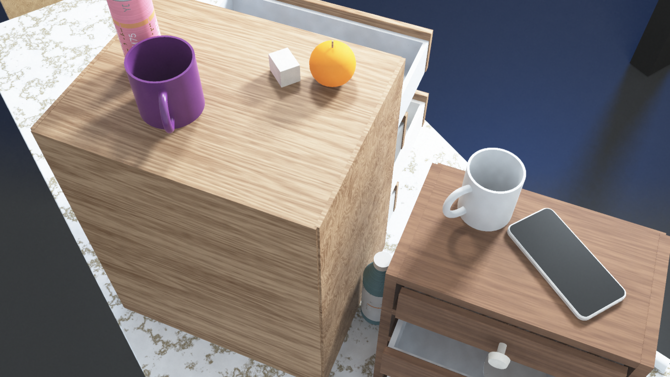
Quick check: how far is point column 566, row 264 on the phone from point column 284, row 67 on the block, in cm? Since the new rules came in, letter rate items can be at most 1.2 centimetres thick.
Roughly 44.4 centimetres in a straight line.
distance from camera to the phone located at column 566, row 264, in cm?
Approximately 87.5 centimetres.
